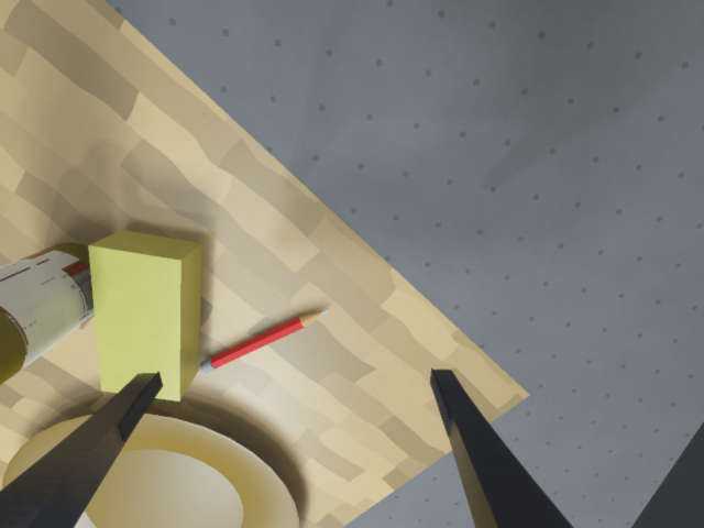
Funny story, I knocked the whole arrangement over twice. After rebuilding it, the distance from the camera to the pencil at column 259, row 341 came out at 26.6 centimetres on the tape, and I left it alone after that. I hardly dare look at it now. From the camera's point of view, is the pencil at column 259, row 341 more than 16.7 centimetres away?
yep
